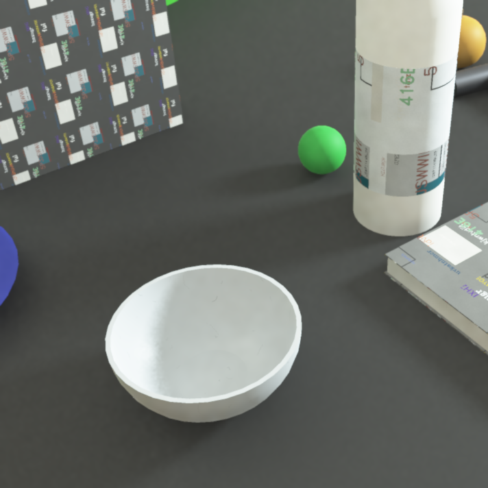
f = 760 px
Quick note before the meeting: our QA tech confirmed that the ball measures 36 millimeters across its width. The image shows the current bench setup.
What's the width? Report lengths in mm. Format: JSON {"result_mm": 36}
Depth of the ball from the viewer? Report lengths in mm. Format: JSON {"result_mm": 570}
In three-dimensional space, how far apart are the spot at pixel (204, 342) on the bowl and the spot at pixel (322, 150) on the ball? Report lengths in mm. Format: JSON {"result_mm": 190}
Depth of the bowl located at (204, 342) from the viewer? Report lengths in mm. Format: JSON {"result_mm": 448}
